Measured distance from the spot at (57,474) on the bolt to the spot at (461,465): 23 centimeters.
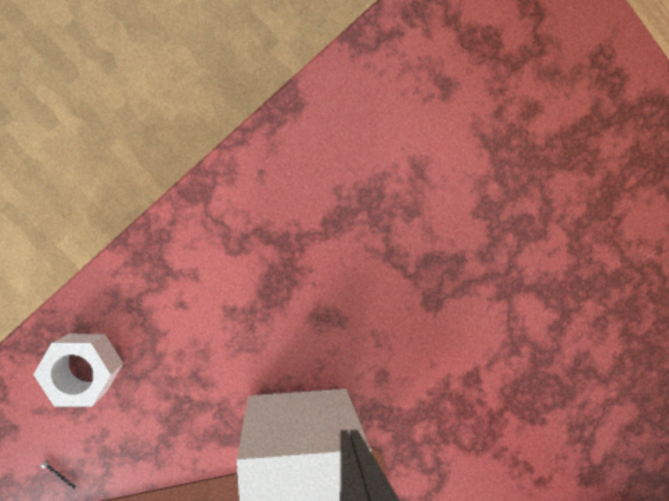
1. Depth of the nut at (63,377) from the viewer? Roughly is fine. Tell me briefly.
20 centimeters.
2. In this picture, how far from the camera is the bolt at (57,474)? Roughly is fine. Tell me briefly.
21 centimeters.
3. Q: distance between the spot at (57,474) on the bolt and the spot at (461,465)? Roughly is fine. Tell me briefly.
23 centimeters
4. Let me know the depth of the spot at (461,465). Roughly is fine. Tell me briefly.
It's 24 centimeters away.
